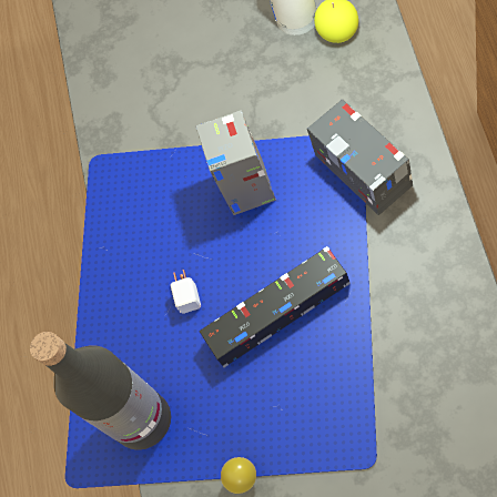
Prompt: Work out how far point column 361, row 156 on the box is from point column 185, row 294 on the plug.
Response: approx. 28.7 centimeters

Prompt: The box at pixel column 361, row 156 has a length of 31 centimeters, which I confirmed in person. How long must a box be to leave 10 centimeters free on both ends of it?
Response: 51 centimeters

